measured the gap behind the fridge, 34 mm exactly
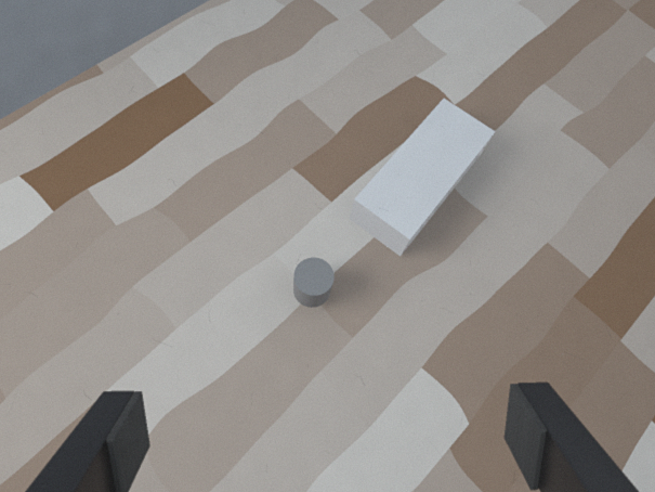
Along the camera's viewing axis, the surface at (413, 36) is 523 mm out.
